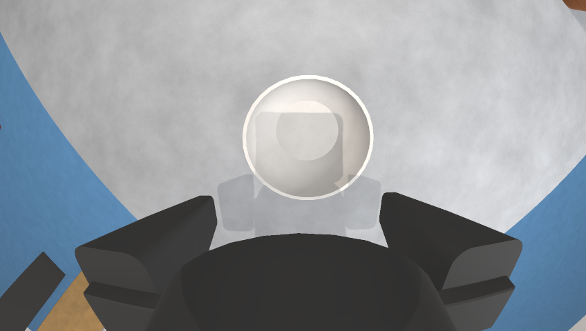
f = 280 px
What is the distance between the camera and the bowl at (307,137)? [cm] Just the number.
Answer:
25.7
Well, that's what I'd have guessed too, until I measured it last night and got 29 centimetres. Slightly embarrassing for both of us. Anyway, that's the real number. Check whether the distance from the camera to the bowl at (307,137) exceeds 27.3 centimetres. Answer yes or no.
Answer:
yes
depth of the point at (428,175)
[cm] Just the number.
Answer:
30.9
